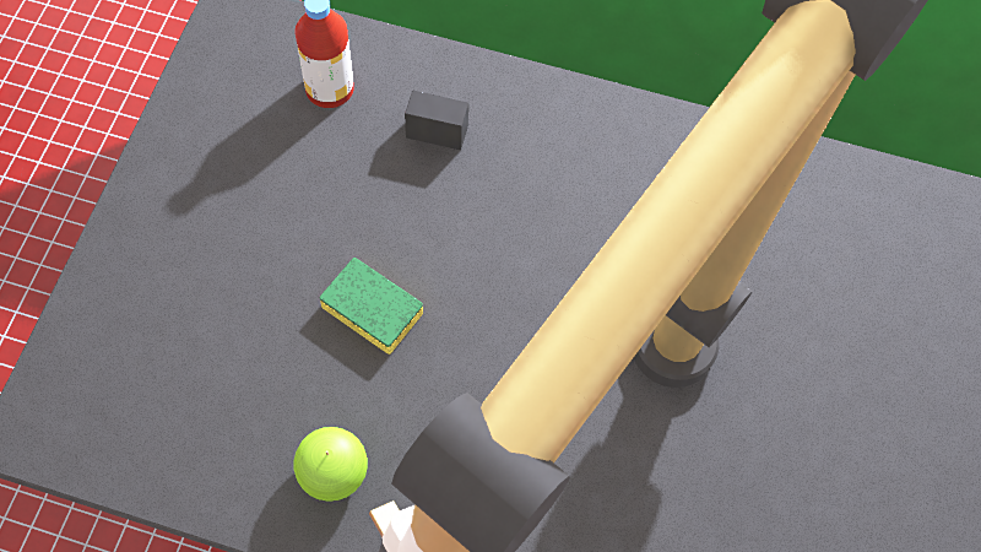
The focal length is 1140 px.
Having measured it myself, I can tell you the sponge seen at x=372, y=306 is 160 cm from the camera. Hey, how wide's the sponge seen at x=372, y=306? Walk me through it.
Distance from the camera ≈ 160.0 cm (as stated)
Endpoints: (354, 329), (388, 281)
Apparent span = √((388 − 354)² + (329 − 281)²) = 59 px
Physical span = distance from the camera × apparent span / focal length = 160.0 × 59 / 1140 = 8.3 cm
